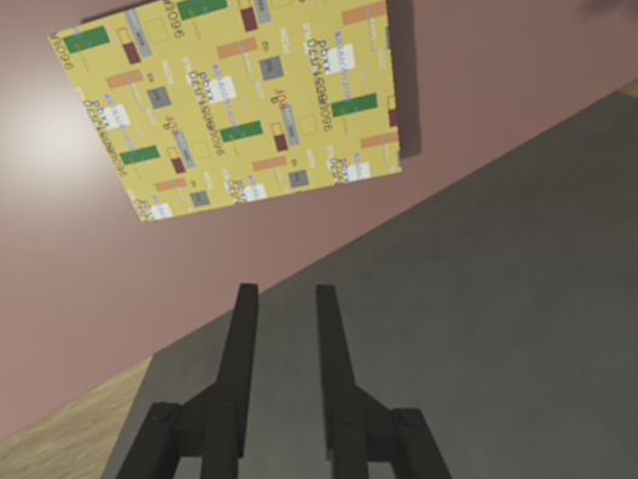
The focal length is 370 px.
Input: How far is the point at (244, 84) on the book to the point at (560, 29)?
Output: 23.7 cm
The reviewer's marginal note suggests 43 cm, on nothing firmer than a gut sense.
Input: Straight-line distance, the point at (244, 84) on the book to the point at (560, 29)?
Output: 23.7 cm
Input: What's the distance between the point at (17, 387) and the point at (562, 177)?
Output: 99.7 cm
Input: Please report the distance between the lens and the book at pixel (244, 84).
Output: 27.7 cm
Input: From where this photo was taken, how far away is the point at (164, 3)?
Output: 24.4 cm
